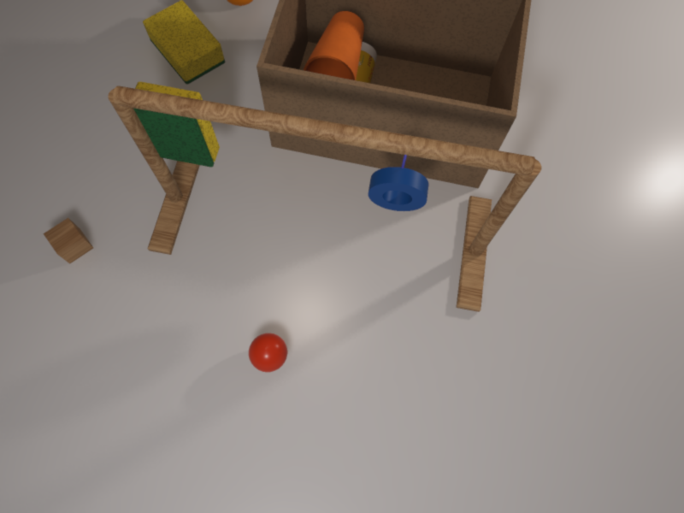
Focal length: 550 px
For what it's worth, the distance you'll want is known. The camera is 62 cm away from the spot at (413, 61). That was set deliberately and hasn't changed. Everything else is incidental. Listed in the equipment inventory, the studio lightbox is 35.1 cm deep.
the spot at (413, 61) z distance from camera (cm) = 62
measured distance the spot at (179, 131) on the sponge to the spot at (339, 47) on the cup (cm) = 18.2
